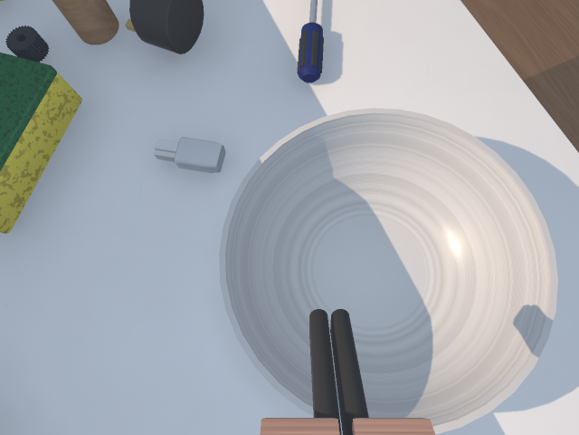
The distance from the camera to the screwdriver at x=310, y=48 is 26 cm.
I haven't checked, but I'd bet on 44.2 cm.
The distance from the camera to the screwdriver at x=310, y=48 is 26 cm.
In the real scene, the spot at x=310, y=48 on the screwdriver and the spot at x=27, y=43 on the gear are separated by 19.9 cm, point to point.
